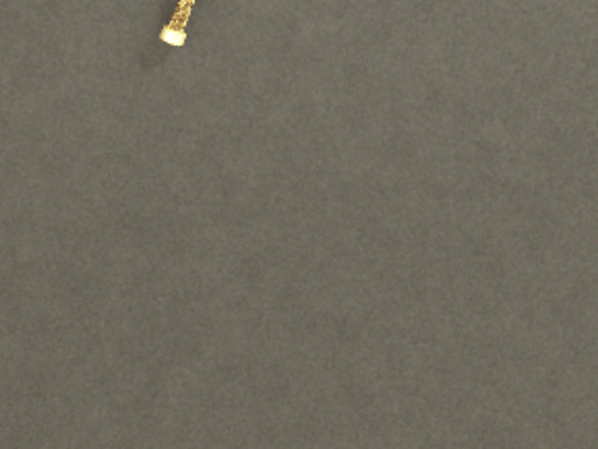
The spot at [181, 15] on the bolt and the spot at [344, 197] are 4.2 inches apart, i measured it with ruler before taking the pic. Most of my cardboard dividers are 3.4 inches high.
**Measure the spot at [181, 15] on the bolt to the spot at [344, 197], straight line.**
Using the given value, 4.2 inches.

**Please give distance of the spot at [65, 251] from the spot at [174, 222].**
Straight line: 1.9 inches.

